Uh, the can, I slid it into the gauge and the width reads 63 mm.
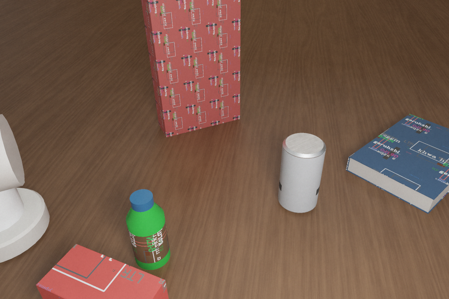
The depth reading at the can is 571 mm.
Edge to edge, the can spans 63 mm.
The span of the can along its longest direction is 132 mm.
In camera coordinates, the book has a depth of 679 mm.
